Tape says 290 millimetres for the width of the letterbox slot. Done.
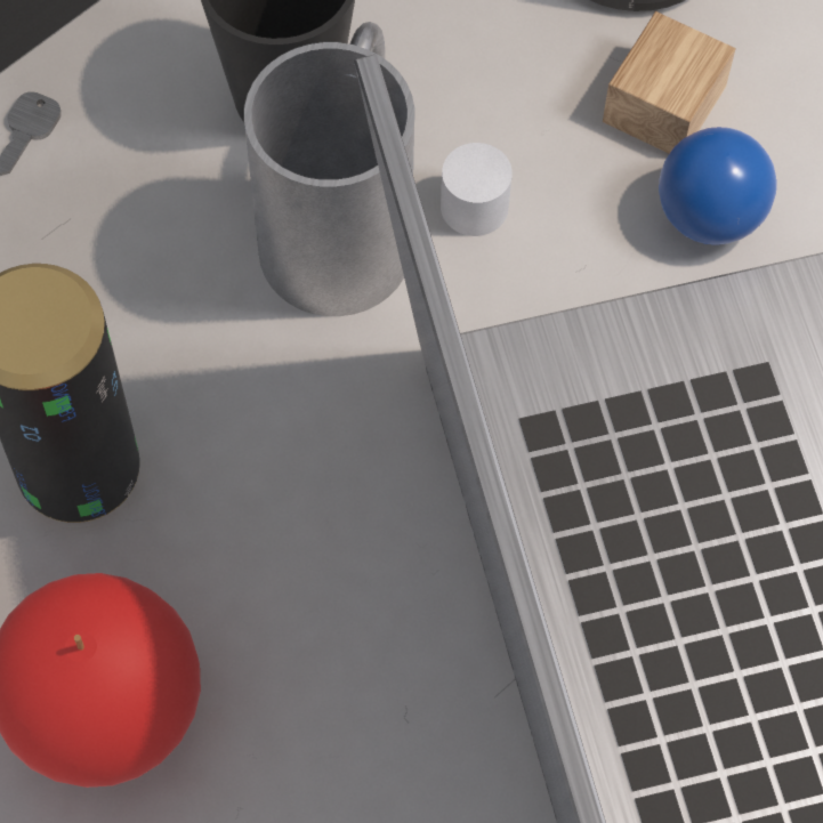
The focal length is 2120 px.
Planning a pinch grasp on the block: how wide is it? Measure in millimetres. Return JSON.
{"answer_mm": 45}

